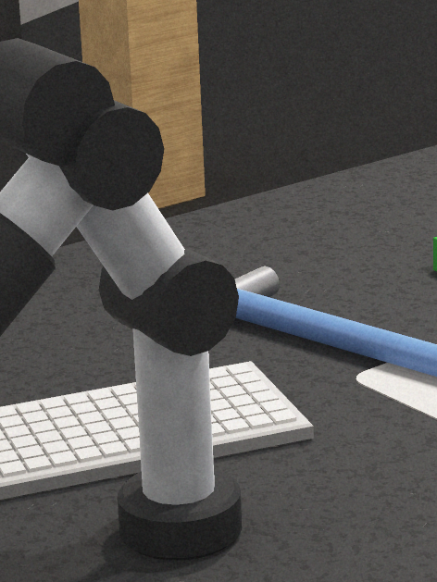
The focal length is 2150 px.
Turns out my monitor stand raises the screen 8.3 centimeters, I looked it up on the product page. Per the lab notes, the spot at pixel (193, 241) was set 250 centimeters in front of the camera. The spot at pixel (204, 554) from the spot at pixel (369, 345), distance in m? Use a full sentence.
The 3D distance between the spot at pixel (204, 554) and the spot at pixel (369, 345) comes to 0.42 m.
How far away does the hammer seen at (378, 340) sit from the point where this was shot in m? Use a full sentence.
The camera sees the hammer seen at (378, 340) at a depth of 2.14 m.
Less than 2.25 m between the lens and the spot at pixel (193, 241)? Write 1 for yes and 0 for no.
0
